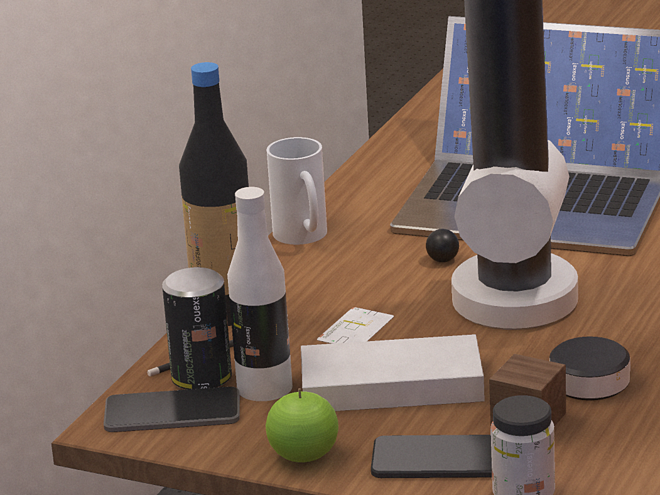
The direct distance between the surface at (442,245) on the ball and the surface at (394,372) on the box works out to 0.31 meters.
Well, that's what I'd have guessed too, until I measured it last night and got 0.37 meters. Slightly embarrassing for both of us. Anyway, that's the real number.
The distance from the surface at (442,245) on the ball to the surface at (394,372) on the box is 0.37 meters.
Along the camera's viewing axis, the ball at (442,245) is 3.17 meters out.
